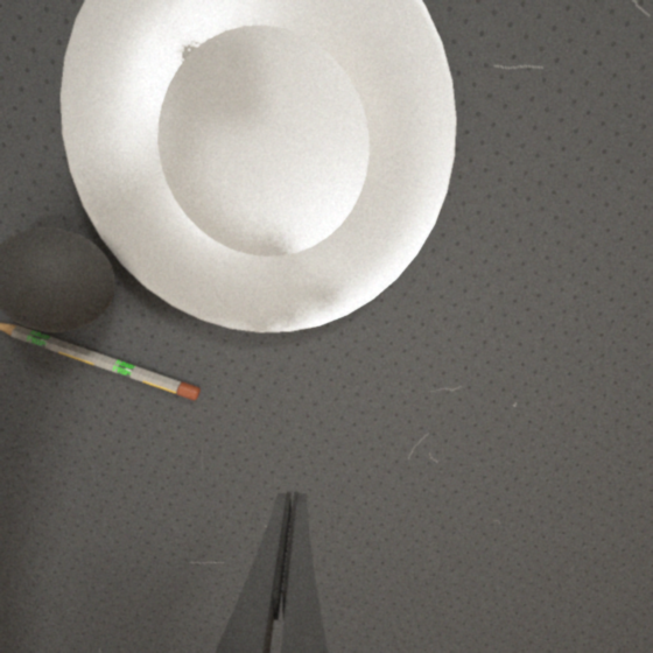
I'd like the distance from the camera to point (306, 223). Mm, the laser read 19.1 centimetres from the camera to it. 19.1 centimetres
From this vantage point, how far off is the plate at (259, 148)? 18.1 centimetres
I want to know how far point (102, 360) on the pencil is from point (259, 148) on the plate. 14.3 centimetres
